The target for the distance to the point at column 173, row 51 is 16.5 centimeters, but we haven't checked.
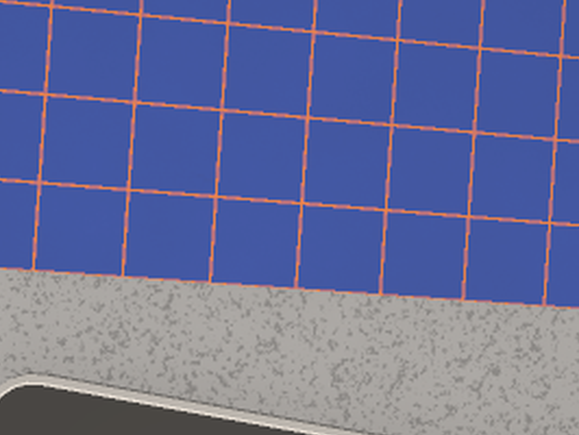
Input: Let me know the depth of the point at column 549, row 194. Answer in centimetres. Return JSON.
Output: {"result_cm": 23.6}
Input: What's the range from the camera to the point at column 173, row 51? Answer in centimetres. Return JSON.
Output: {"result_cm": 22.6}
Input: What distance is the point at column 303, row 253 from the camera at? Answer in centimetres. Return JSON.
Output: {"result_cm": 22.7}
